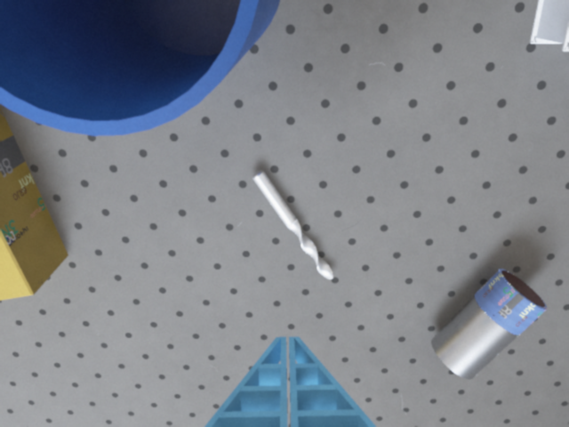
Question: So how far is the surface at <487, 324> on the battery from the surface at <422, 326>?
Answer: About 0.038 meters.

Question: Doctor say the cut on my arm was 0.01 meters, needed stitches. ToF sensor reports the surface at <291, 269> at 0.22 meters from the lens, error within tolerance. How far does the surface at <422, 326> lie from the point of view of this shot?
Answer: About 0.232 meters.

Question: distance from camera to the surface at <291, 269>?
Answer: 0.22 meters.

